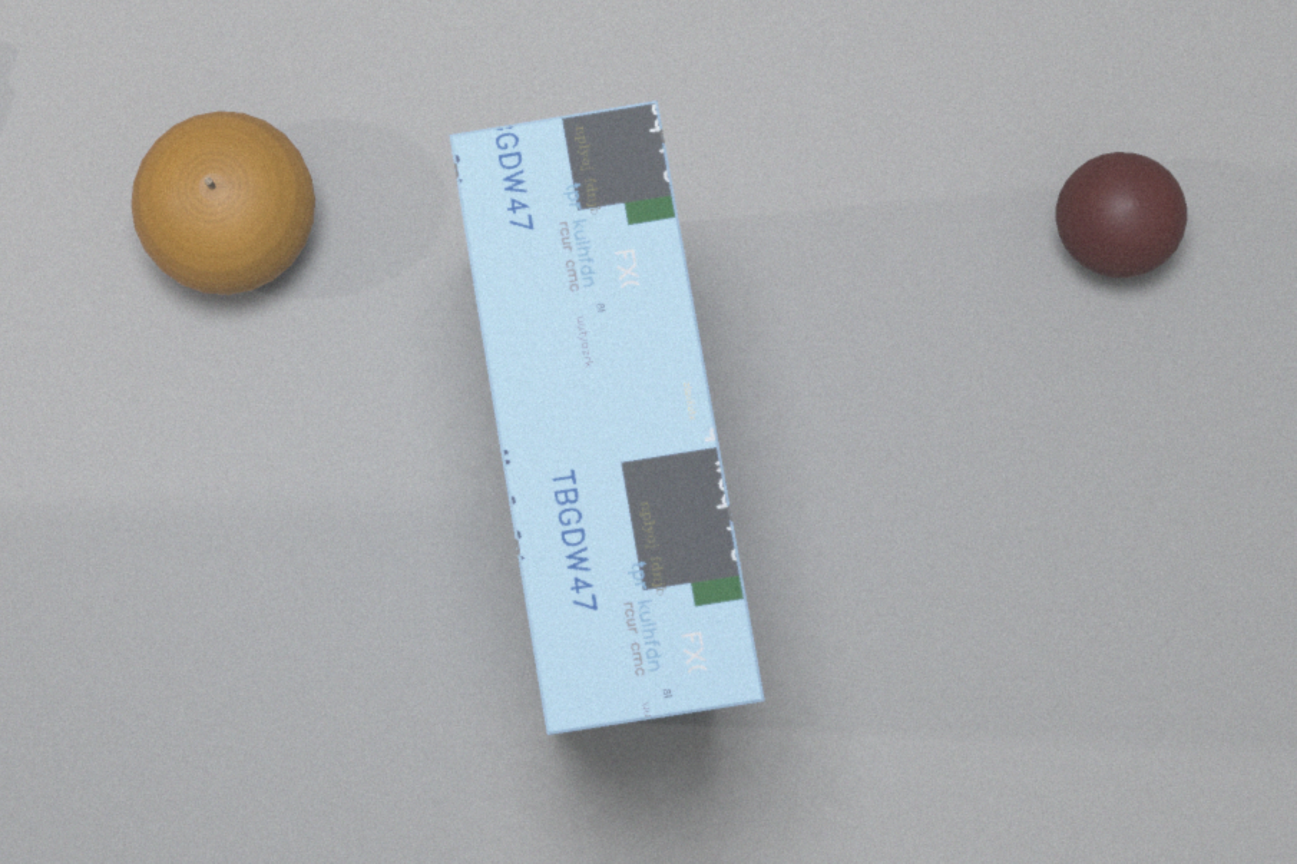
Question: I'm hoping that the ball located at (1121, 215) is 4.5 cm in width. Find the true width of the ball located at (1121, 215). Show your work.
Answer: Depth ~ 82.1 cm
Edge pixels: (1056, 214), (1185, 214)
Apparent size = 1185 - 1056 = 129 px
Focal length ~ 2460 px
Real size = depth * apparent size / focal length = 82.1 * 129 / 2460 = 4.3 cm
